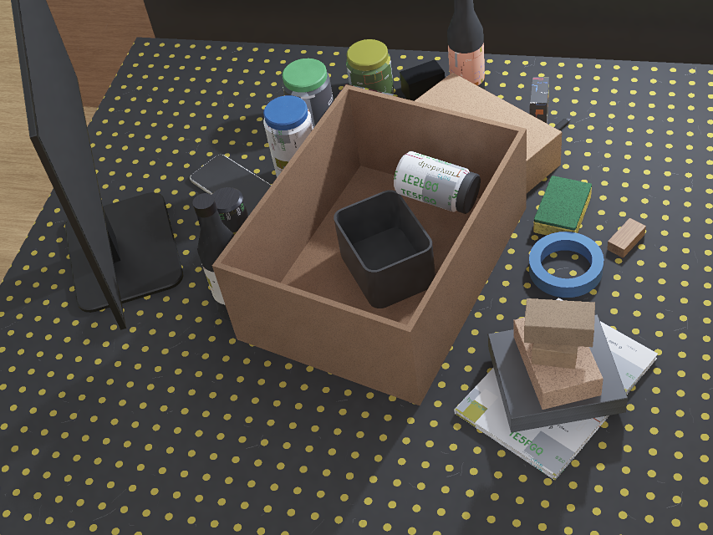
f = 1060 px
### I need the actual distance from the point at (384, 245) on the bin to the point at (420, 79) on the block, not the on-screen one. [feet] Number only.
1.2

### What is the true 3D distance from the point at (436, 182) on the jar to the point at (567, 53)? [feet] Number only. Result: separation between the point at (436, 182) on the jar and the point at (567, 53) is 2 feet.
2

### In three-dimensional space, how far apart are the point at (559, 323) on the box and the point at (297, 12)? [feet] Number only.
3.3

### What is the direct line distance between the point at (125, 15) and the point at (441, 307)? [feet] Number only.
5.5

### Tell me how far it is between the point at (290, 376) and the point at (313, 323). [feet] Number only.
0.4

